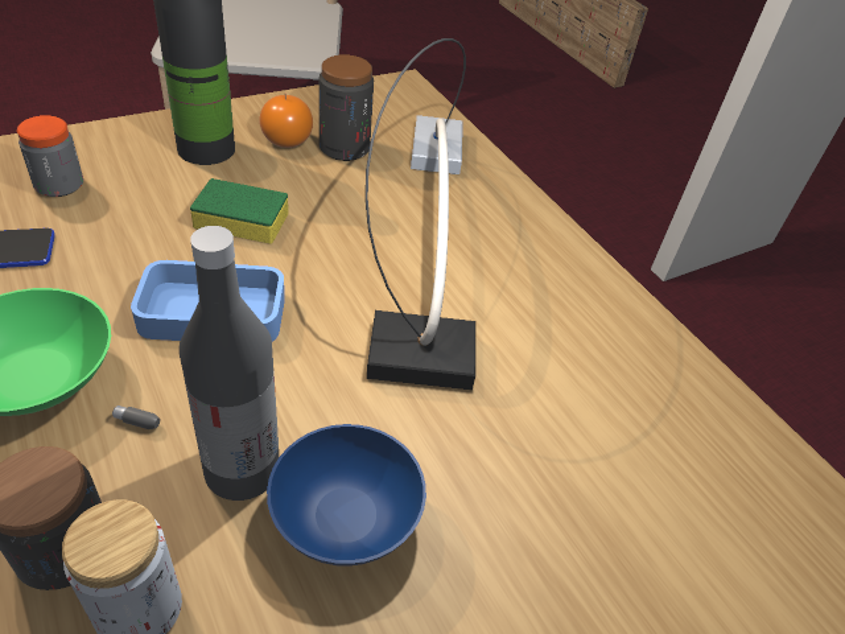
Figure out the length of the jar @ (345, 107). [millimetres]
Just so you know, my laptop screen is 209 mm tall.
154 mm

